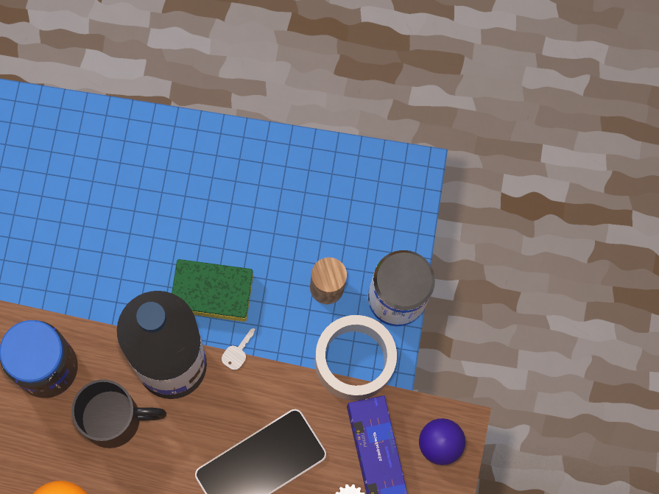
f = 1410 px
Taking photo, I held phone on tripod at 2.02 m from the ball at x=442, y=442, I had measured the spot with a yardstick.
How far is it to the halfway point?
1.01 m

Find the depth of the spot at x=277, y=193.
2.17 m

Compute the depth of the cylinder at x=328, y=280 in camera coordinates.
2.05 m

